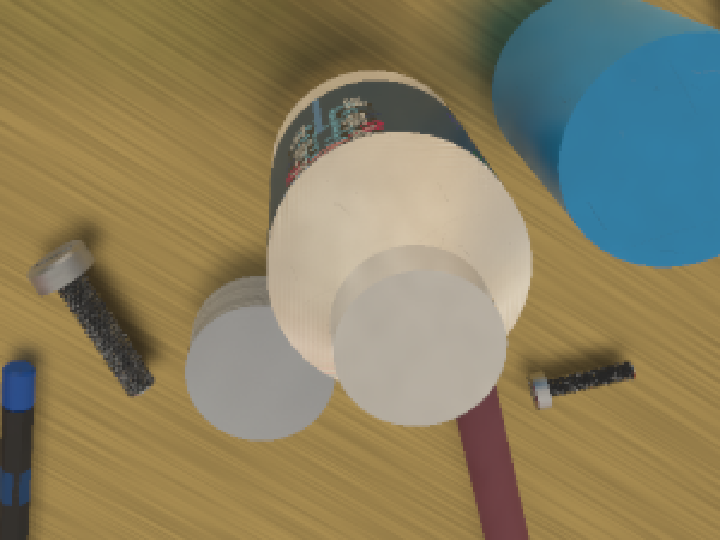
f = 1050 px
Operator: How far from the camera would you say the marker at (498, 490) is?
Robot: 32.4 cm.
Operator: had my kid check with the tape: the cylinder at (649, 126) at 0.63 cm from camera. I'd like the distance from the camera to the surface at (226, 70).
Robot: 28.8 cm.
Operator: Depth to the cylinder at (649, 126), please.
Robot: That 0.63 cm doesn't fit this picture. I'd estimate 22.3 cm.
